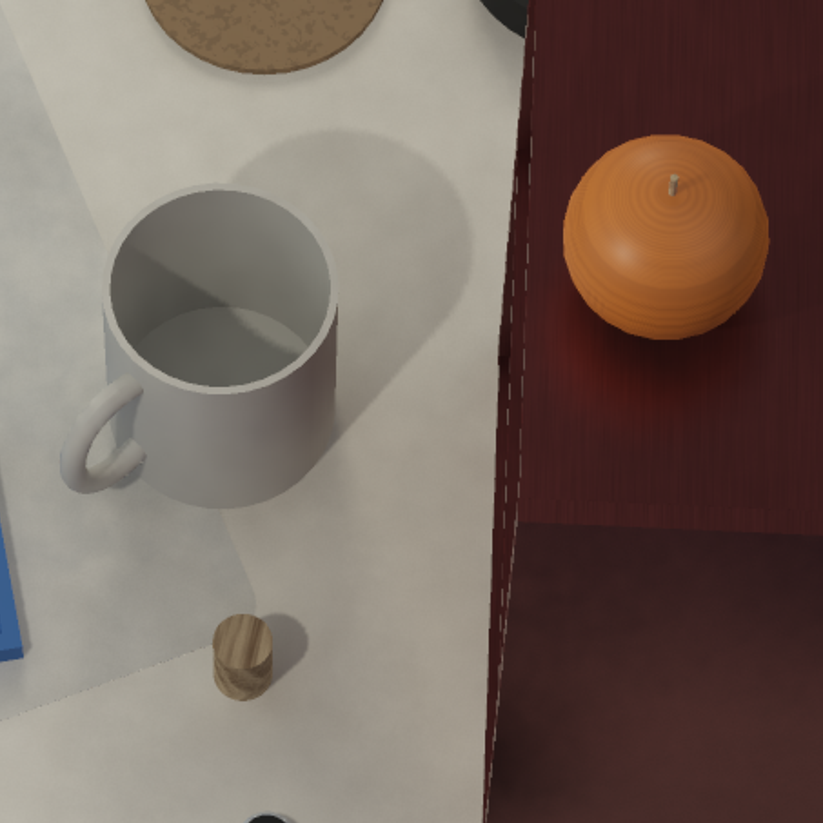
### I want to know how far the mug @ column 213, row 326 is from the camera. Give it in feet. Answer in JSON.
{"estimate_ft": 7.2}

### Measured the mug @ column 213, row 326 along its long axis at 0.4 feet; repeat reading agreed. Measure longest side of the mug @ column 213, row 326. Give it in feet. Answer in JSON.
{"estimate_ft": 0.4}

